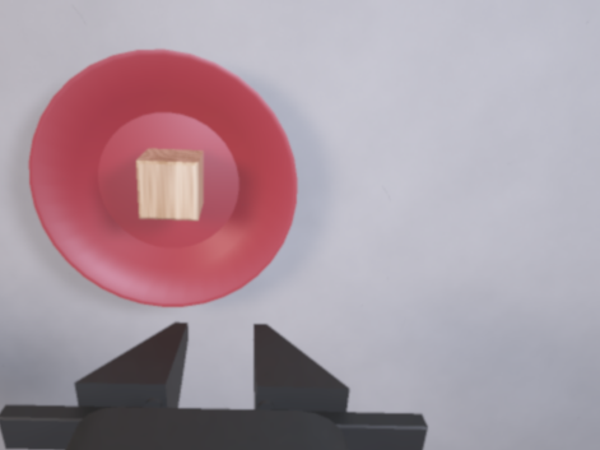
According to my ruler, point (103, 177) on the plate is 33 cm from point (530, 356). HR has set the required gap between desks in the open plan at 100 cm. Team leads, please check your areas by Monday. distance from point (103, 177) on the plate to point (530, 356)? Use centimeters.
33 cm
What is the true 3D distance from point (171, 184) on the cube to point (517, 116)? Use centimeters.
roughly 20.6 cm
